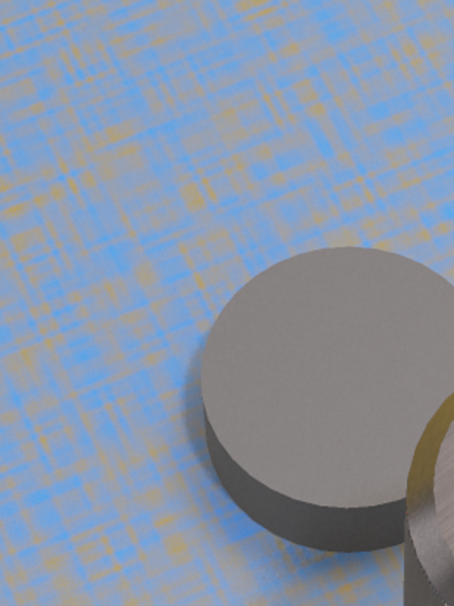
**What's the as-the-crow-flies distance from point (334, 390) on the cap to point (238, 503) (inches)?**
Roughly 1.2 inches

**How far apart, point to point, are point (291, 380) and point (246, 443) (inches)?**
Roughly 0.6 inches

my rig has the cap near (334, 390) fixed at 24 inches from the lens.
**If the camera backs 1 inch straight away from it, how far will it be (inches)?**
25 inches

